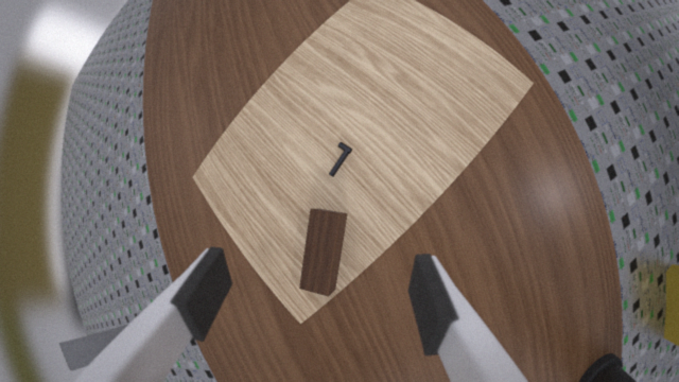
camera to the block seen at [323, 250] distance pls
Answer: 10.6 inches.
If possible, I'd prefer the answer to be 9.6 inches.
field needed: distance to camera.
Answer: 10.6 inches.
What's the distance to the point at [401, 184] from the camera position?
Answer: 11 inches.
